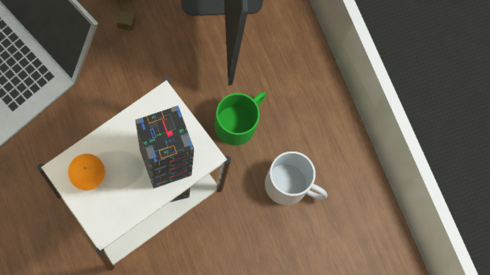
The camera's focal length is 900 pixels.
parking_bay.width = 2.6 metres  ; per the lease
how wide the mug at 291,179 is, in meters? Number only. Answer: 0.1
